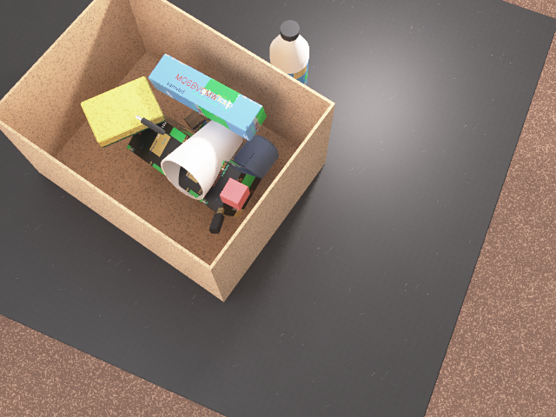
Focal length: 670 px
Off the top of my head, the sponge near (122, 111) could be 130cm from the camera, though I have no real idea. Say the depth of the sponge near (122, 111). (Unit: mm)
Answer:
1031 mm.
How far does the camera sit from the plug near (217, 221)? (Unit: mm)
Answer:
986 mm.
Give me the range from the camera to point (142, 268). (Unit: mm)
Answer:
1110 mm.
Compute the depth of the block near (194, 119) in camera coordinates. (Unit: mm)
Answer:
1133 mm.
